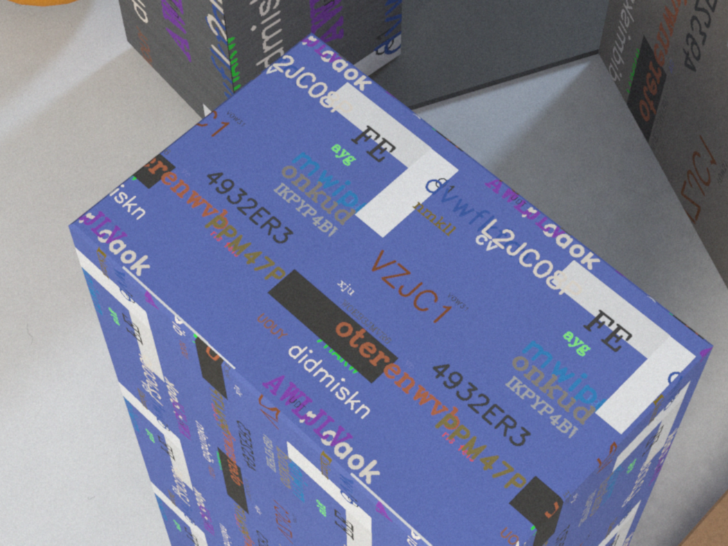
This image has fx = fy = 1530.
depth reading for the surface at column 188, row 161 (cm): 29
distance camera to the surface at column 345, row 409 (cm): 27
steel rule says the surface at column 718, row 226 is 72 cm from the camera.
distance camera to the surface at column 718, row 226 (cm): 72
